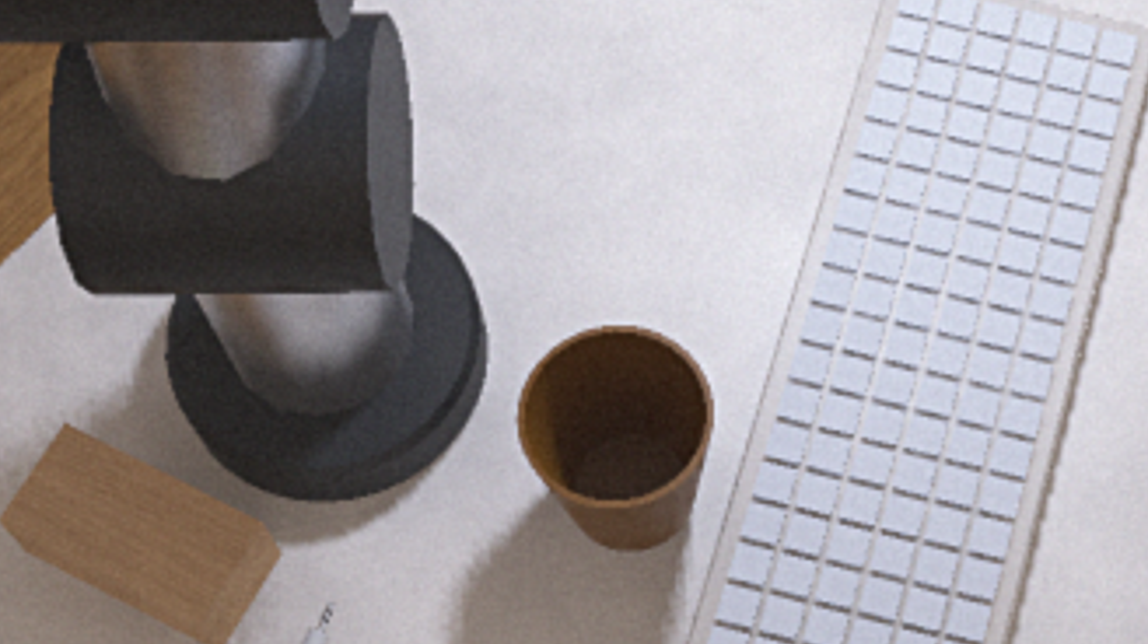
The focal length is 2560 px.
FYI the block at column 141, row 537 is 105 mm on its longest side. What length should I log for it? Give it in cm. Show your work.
True span ≈ 10.5 cm (your figure)
So the length is 10.5 cm.
